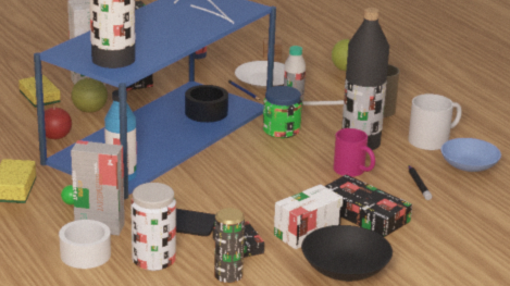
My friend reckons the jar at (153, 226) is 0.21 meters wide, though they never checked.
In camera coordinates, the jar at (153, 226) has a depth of 2.25 meters.
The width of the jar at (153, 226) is 0.08 meters.
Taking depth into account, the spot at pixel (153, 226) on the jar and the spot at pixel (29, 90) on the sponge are 0.78 meters apart.
